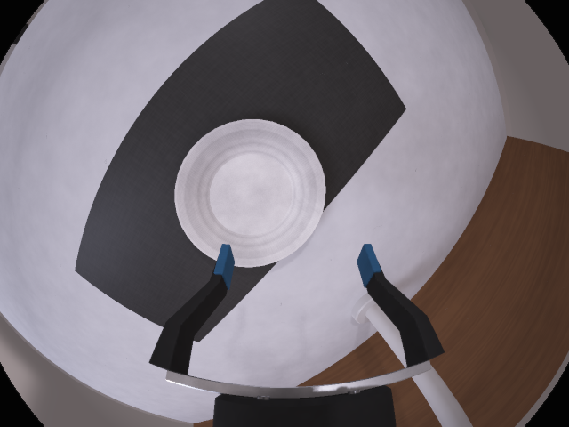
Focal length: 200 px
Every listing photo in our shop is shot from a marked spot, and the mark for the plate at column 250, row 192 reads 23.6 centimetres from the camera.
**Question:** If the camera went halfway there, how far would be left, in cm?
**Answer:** Going by the figure you gave, it's 11.8 cm.

